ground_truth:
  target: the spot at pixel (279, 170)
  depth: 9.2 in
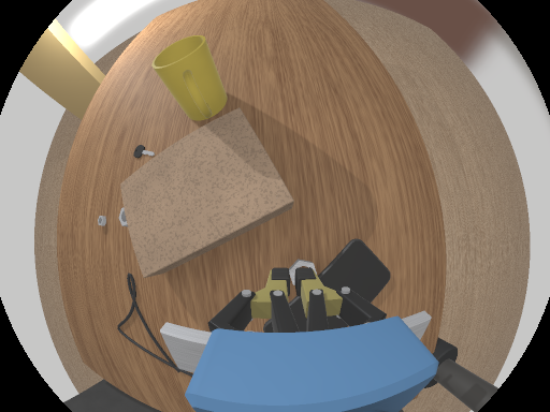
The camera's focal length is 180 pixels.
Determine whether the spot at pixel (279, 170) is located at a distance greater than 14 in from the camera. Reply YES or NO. NO
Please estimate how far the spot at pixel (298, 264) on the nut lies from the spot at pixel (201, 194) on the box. approximately 5.2 in
